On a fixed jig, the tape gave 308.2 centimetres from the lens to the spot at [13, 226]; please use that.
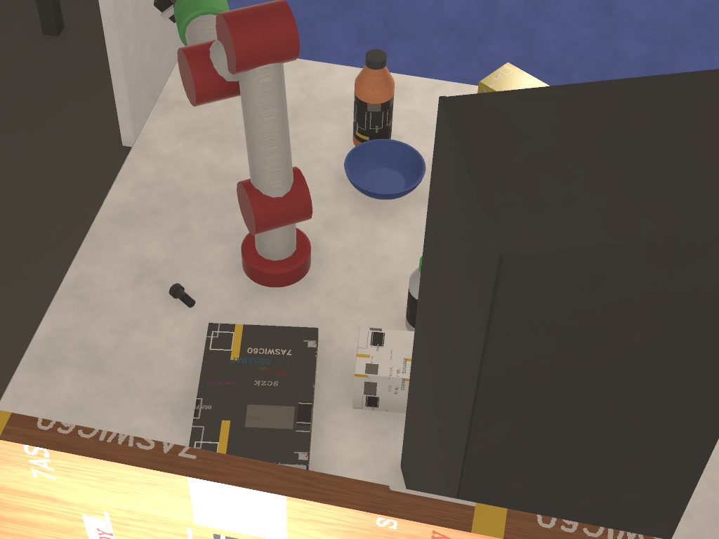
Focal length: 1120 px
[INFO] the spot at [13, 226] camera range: 308.2 centimetres.
